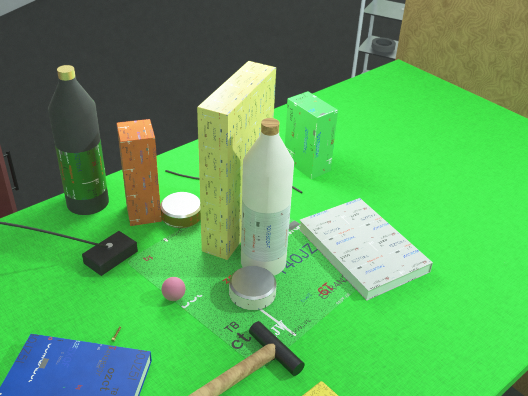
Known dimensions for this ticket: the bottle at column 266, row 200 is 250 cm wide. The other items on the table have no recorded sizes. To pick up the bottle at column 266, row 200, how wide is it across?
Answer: About 8.5 cm, going by the photo. Is 250 cm a typo?
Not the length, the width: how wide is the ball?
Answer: 4.1 cm
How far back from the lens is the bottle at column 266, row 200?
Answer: 108.5 cm
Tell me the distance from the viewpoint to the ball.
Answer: 111.4 cm
